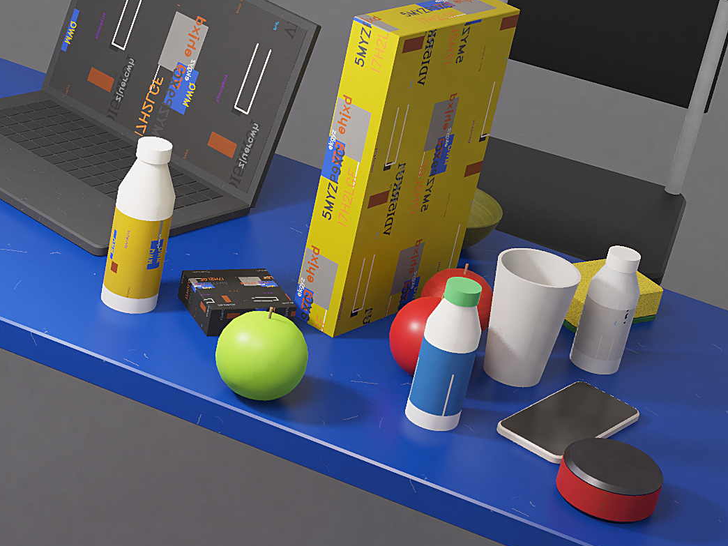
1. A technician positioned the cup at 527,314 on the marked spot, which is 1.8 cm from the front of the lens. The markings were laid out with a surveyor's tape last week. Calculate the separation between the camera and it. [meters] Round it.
About 1.8 metres, going by the photo. Is 1.8 cm a typo?
